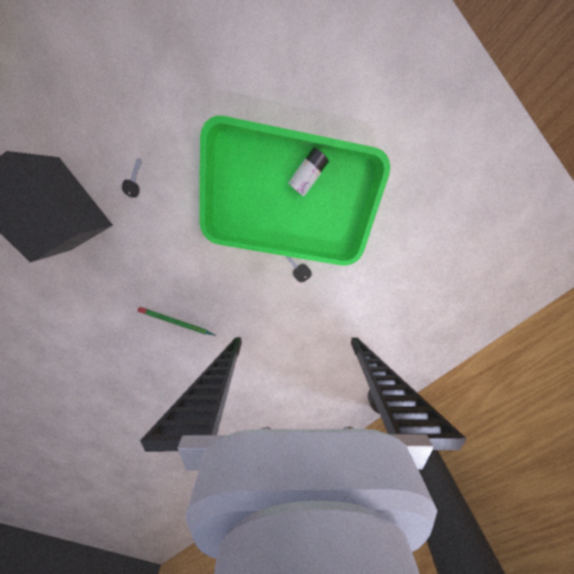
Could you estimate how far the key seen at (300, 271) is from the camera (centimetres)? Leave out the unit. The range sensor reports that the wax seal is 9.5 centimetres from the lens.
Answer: 34.5
